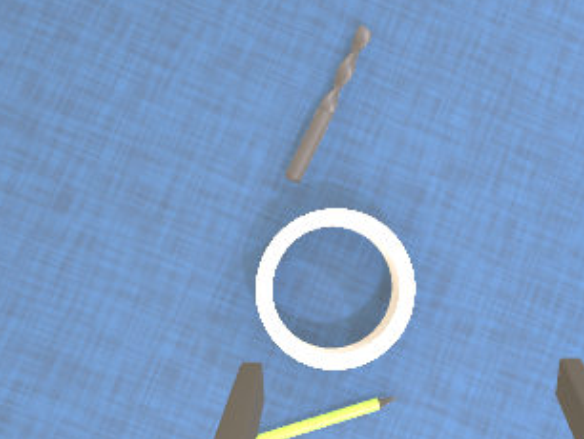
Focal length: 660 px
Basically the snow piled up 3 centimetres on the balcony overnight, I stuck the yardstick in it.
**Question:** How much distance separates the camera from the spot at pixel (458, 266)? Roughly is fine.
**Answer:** 42 centimetres

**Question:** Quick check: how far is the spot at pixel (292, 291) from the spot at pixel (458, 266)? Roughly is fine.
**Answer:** 11 centimetres

